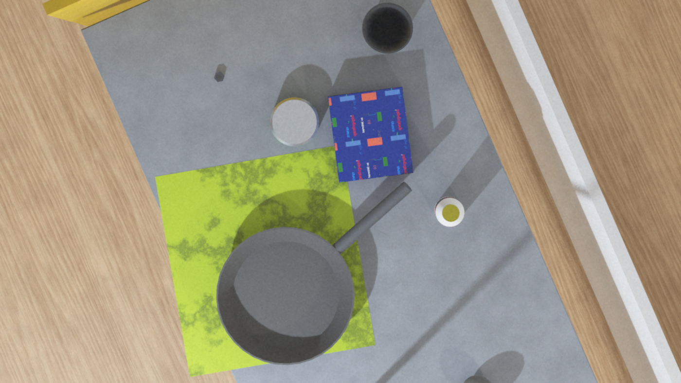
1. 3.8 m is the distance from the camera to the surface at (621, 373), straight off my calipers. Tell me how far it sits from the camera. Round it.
I'll go with the given 3.8 m.
